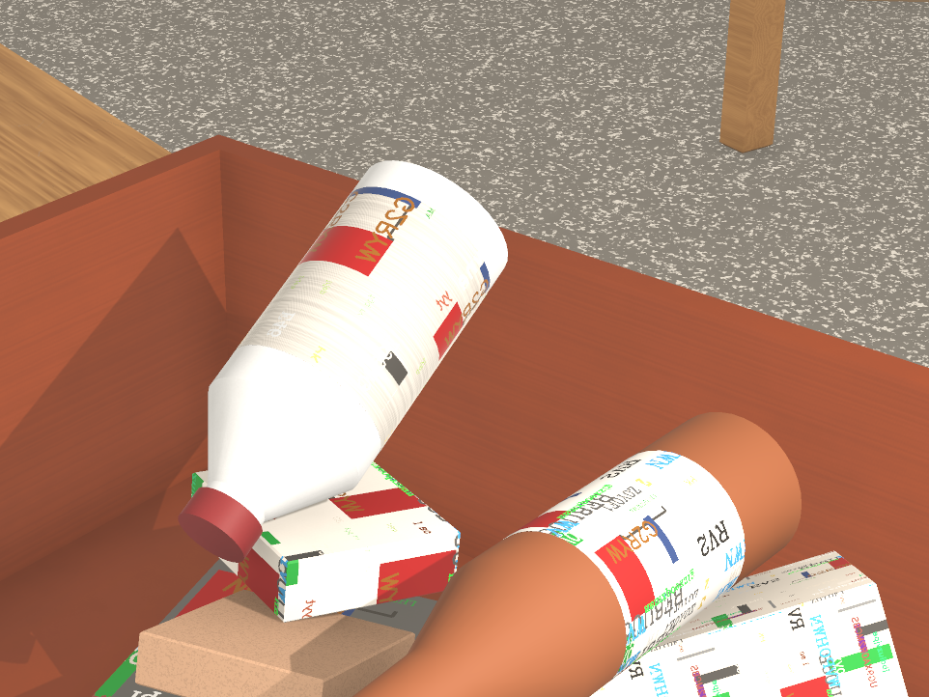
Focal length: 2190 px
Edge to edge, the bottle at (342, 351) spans 6.8 cm.
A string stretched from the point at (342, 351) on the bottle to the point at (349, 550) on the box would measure 7.6 cm.
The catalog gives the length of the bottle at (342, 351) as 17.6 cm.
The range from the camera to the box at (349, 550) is 84.1 cm.
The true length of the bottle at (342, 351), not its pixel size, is 17.6 cm.
